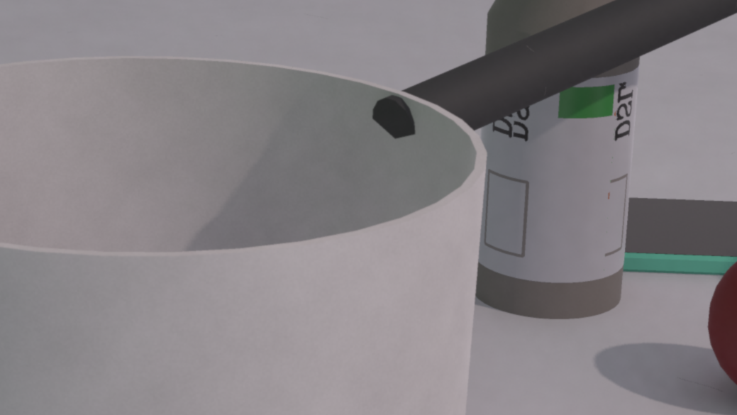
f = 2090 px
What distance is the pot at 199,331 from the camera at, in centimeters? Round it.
53cm

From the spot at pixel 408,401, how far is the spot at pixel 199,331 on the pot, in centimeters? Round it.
7cm

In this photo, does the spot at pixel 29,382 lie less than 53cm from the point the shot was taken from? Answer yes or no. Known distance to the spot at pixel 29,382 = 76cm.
no

